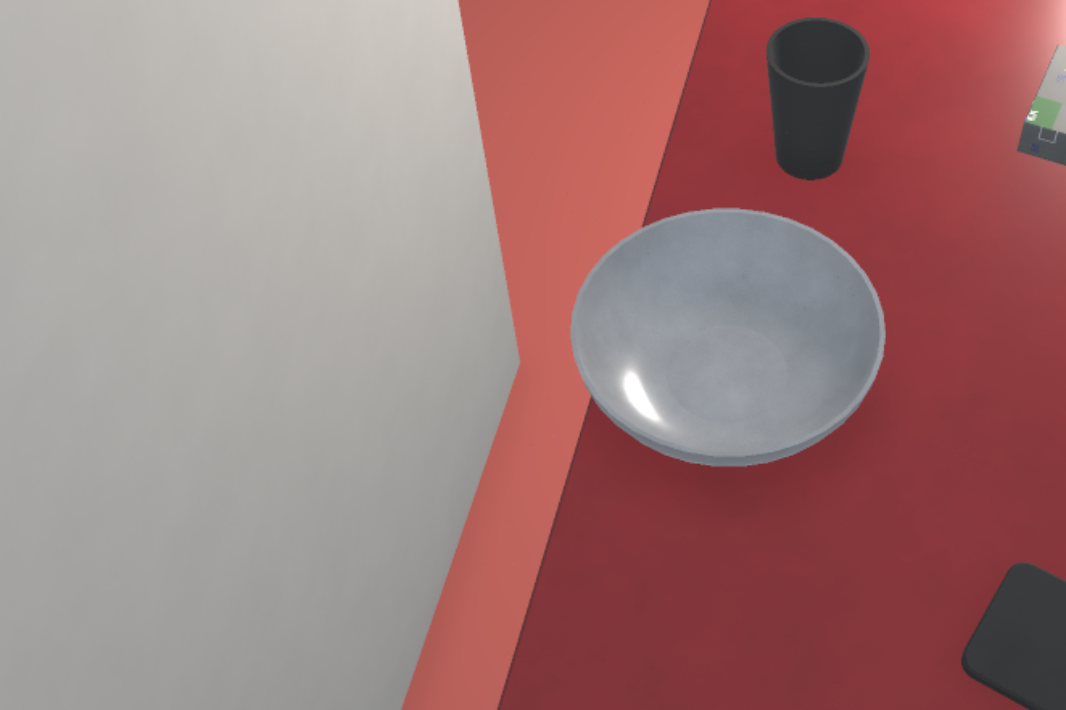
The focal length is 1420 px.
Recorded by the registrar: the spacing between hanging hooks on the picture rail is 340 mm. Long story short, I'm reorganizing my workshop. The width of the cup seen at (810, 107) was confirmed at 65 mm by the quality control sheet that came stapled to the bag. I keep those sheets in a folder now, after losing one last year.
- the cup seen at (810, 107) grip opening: 65 mm
